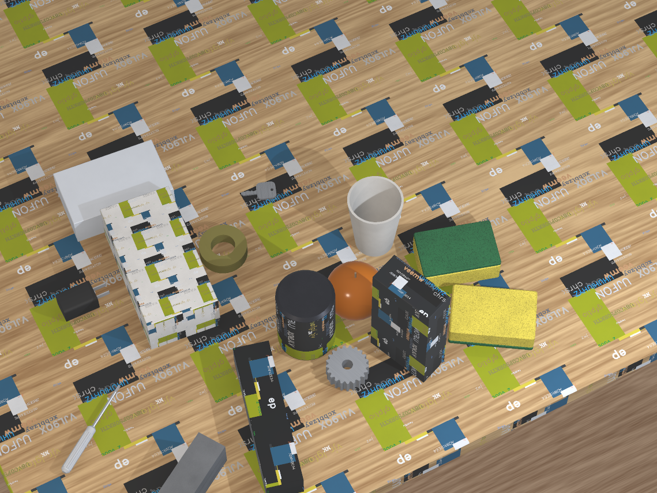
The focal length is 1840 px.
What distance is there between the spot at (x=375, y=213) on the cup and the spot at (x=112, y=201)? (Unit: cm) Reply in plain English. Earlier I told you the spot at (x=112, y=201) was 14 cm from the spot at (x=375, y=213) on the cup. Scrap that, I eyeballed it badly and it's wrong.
Around 34 cm, point to point.

